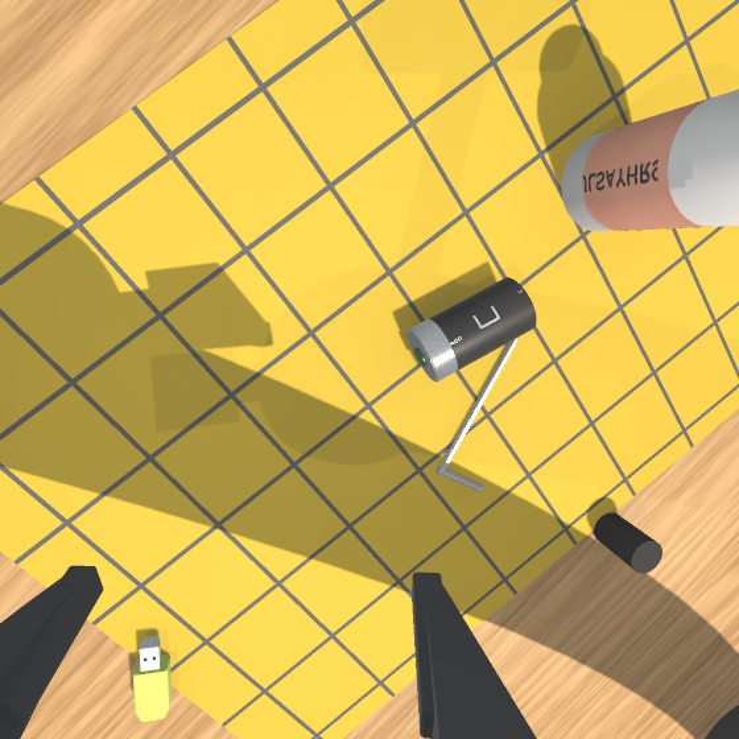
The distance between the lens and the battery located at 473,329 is 209 millimetres.
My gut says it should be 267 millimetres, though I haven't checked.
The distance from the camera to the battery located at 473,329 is 209 millimetres.
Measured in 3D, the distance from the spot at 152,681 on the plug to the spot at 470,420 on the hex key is 186 millimetres.
